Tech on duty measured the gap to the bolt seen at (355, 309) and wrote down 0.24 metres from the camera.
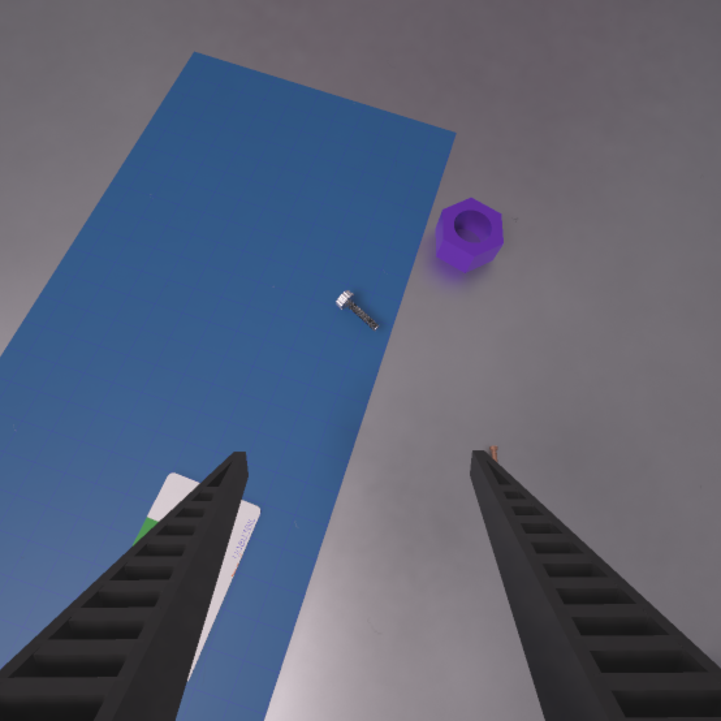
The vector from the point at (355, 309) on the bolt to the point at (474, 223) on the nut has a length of 0.088 metres.
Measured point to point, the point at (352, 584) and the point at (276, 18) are 0.358 metres apart.
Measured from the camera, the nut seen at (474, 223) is 0.263 metres away.
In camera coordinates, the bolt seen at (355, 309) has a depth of 0.24 metres.
